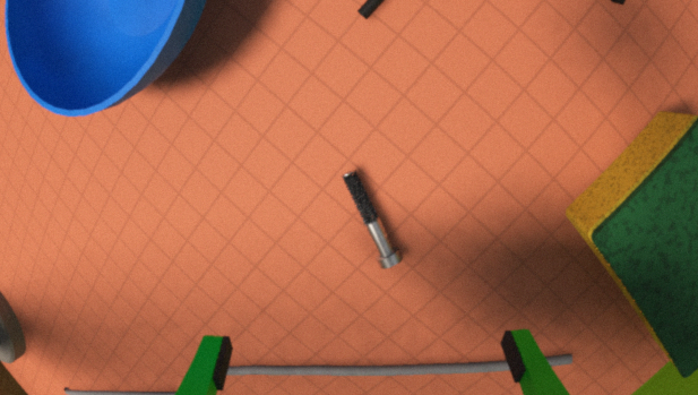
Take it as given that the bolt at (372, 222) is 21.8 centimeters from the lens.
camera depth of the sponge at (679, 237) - 15.3 centimeters.
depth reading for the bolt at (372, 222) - 21.8 centimeters.
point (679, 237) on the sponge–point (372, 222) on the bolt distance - 16.4 centimeters.
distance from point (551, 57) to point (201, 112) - 20.5 centimeters.
